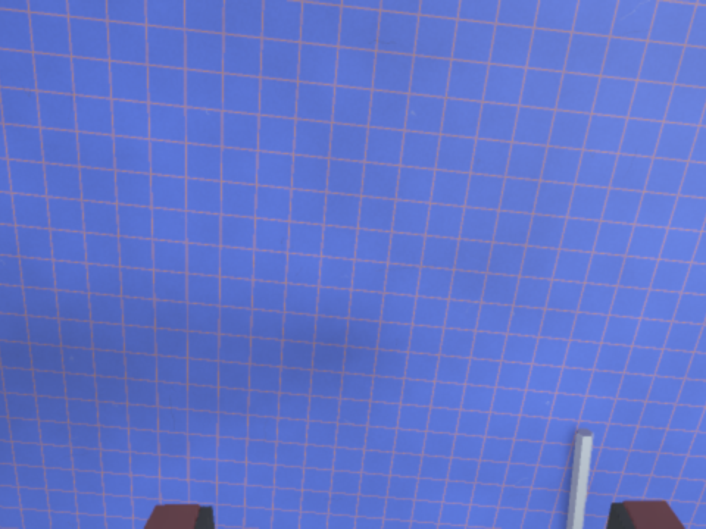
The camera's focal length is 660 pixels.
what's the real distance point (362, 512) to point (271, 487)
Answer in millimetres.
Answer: It comes to 33 mm.
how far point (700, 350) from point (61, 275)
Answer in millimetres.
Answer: The distance is about 197 mm.
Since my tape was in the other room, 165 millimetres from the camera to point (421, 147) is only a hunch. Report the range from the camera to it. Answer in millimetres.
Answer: It's 179 mm away.
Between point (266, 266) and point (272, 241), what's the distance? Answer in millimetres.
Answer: It comes to 8 mm.
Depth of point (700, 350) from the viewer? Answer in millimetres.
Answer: The depth is 201 mm.
